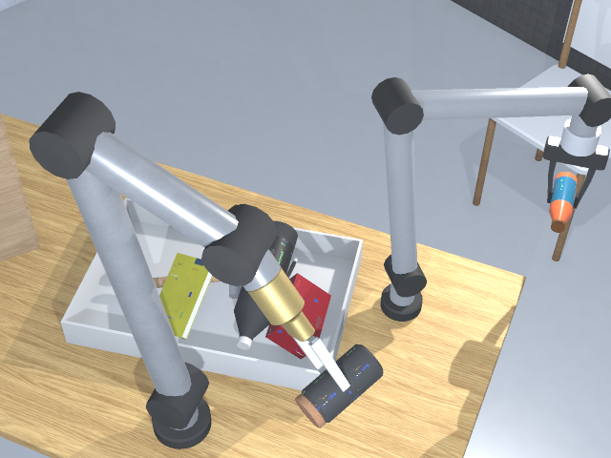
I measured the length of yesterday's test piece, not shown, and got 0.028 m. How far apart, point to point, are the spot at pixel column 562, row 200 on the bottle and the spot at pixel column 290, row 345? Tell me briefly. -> About 0.7 m apart.
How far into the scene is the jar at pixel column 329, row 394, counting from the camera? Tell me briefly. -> 1.6 m.
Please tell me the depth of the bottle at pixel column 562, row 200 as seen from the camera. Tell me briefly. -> 2.1 m, roughly.
